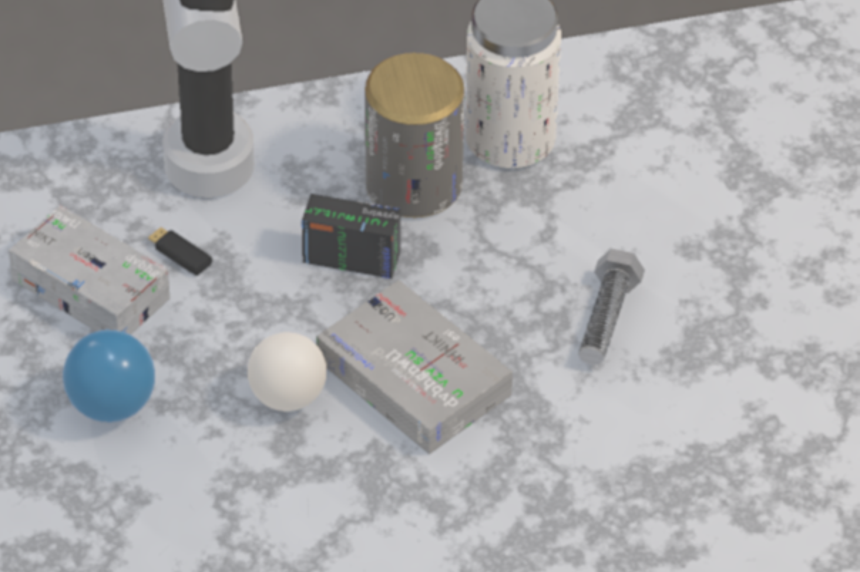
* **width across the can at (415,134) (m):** 0.07
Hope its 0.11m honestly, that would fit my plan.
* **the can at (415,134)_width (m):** 0.07
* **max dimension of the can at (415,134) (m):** 0.13
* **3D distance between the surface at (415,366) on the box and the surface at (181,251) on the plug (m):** 0.22
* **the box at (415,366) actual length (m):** 0.13
